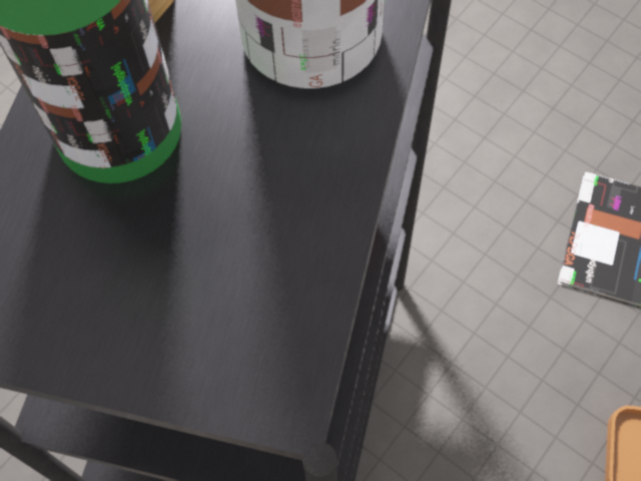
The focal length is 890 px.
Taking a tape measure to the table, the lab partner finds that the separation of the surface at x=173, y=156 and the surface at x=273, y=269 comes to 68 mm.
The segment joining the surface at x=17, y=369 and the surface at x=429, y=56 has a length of 331 mm.
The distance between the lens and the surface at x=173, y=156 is 375 mm.
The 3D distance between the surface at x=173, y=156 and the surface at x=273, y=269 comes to 68 mm.
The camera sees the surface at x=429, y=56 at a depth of 558 mm.
